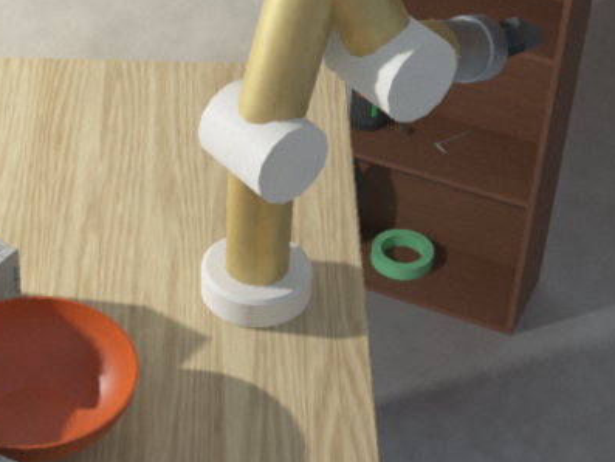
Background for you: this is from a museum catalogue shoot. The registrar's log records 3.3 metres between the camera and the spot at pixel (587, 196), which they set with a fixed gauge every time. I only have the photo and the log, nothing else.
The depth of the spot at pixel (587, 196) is 3.3 metres.
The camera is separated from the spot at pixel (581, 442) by 2.81 metres.
